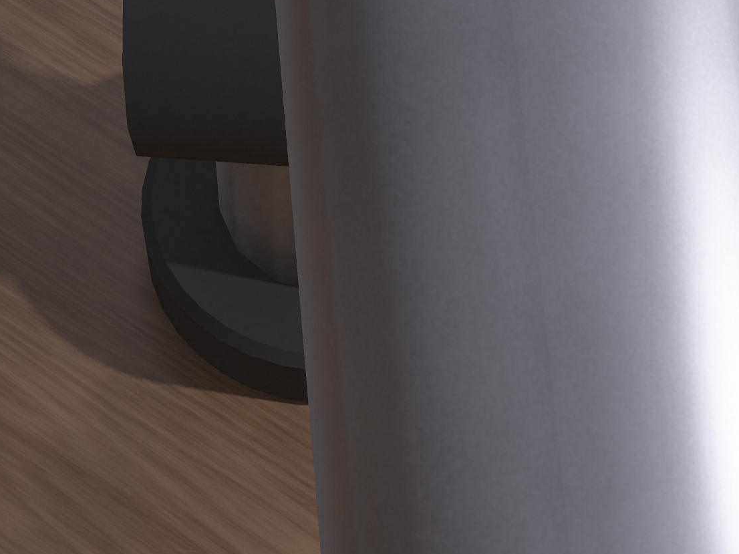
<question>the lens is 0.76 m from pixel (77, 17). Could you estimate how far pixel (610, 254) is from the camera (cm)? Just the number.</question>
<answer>26.1</answer>
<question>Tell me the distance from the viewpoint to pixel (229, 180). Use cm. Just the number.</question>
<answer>62.2</answer>
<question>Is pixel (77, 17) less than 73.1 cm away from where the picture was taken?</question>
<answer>nope</answer>
